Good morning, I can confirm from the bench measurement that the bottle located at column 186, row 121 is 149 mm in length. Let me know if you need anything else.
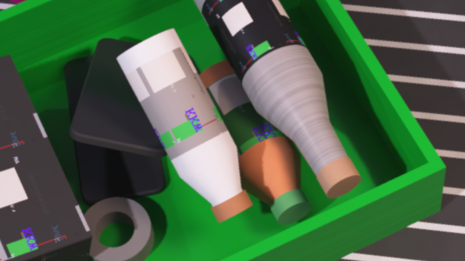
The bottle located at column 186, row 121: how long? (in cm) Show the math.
Physical span = 14.9 cm (from the question)
So the length is 14.9 cm.
